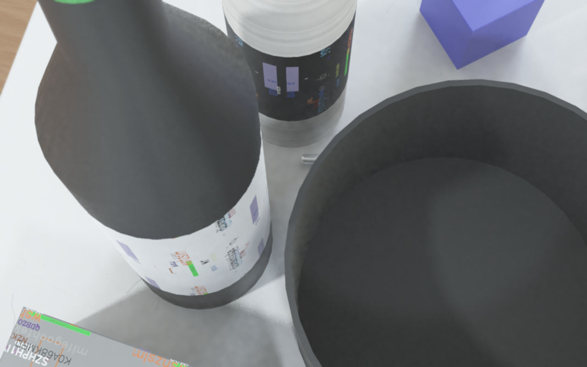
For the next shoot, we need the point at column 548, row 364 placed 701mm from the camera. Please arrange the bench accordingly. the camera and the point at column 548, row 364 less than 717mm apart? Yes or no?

yes

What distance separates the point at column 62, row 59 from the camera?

The point at column 62, row 59 is at a depth of 260mm.

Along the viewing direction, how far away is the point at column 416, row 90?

The range from the camera to the point at column 416, row 90 is 408mm.

